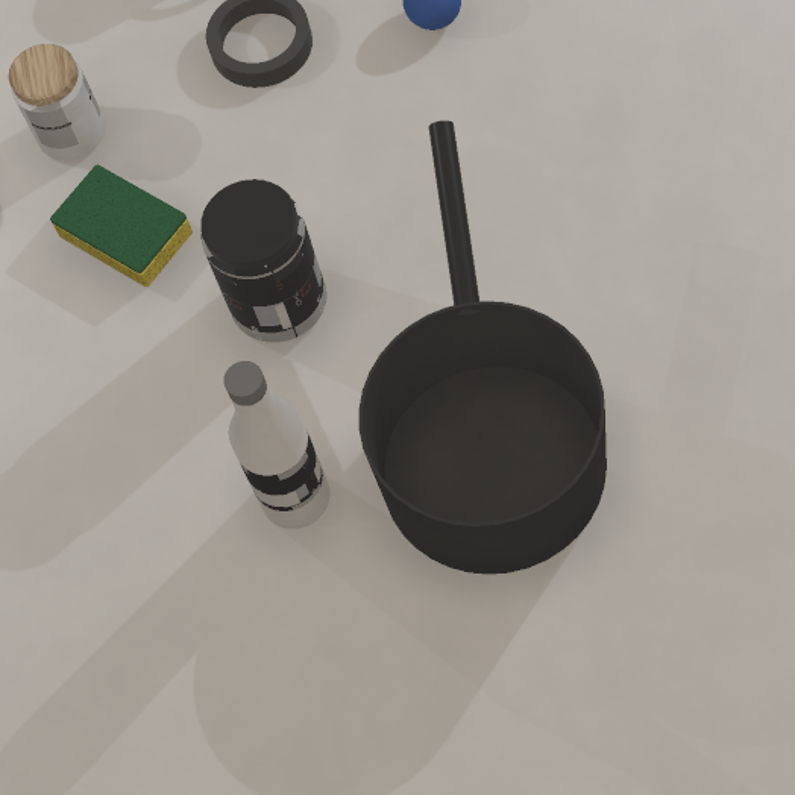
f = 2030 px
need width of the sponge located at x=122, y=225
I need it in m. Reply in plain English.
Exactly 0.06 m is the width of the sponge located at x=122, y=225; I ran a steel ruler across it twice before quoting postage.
Width-wise, the sponge located at x=122, y=225 comes in at 0.06 m.
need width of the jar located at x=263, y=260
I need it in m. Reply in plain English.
For the jar located at x=263, y=260, the width is 0.07 m.
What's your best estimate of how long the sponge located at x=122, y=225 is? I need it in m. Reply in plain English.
The span of the sponge located at x=122, y=225 along its longest direction is 0.09 m.
